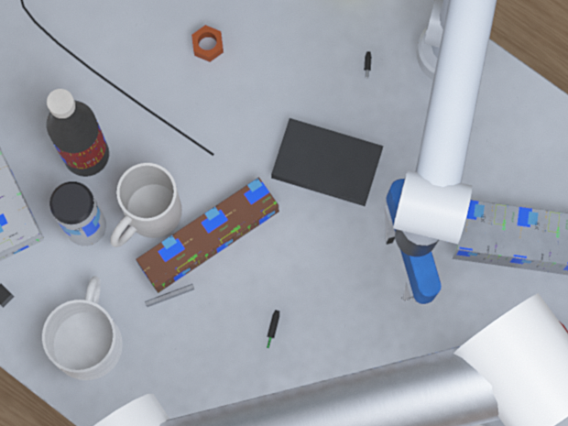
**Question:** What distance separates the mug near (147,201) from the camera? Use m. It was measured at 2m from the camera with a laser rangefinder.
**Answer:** 2m

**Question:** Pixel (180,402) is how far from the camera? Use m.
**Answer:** 1.95m

